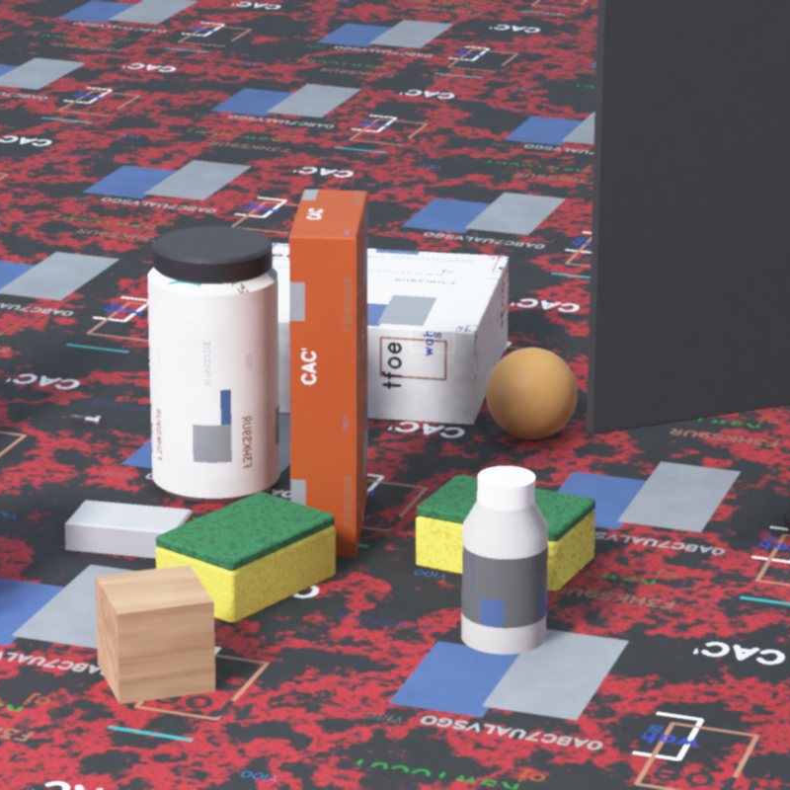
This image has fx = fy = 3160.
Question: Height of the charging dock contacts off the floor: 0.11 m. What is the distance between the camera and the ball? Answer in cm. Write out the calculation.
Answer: True size ≈ 5.6 cm
Opposite edges: (491, 413), (572, 373)
Apparent size = sqrt((572 - 491)^2 + (413 - 373)^2) = 90 px
Distance from the camera = focal length * true size / apparent size = 3160 * 5.6 / 90 = 196.6 cm
